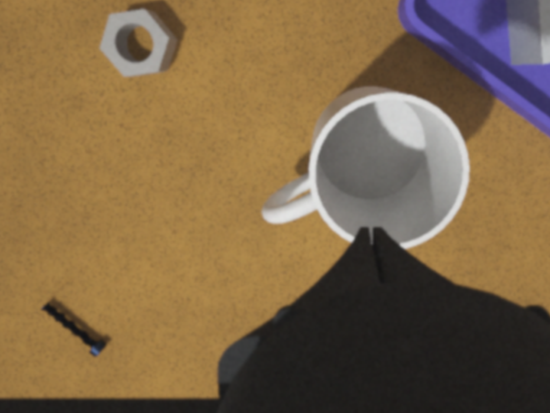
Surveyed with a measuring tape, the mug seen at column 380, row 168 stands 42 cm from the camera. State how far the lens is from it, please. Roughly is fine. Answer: 42 cm.
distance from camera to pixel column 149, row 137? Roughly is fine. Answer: 44 cm.
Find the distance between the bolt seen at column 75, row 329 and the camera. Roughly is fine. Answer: 48 cm.
